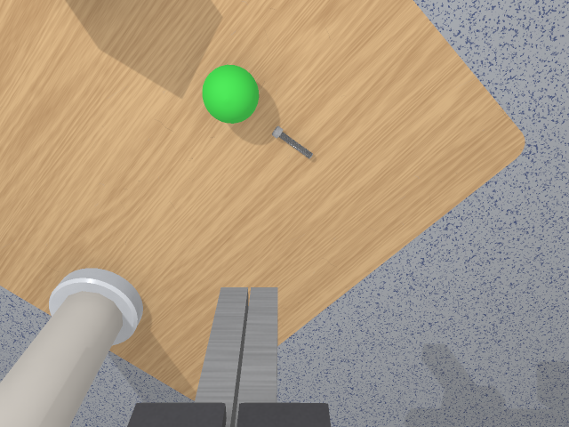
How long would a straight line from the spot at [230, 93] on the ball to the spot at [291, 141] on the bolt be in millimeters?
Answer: About 72 mm.
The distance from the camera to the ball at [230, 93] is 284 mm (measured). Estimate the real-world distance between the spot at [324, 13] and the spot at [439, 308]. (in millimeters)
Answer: About 308 mm.
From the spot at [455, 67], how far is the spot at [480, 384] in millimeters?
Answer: About 368 mm.
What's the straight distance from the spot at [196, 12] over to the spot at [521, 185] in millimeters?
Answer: About 310 mm.
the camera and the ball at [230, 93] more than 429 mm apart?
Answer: Nope.
